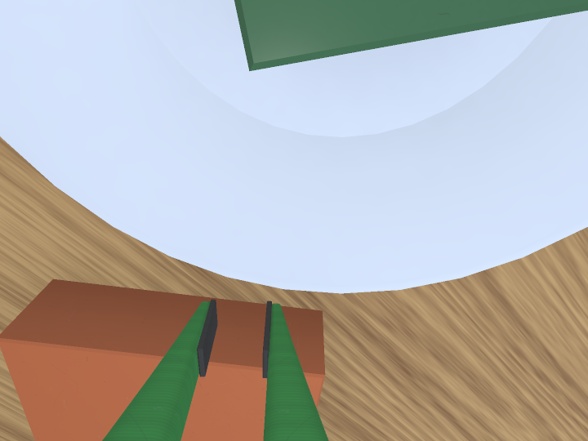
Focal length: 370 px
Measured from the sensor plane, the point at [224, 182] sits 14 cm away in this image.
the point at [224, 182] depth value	14 cm
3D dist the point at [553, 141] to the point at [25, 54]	17.3 cm
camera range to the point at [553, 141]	12.7 cm
